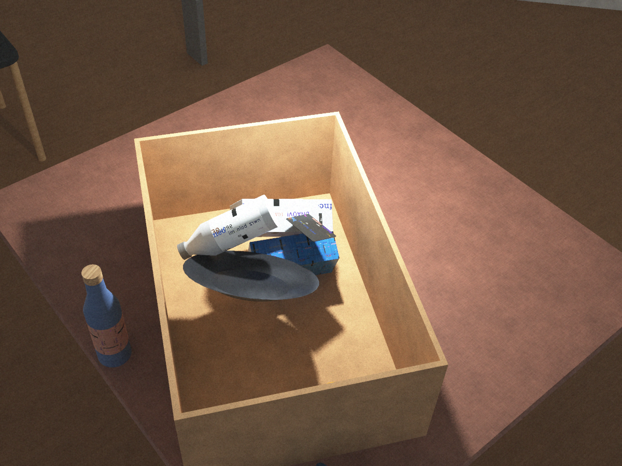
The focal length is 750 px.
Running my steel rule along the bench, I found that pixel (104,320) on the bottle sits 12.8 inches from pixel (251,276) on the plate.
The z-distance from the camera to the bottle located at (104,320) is 61 inches.
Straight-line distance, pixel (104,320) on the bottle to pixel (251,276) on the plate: 12.8 inches.
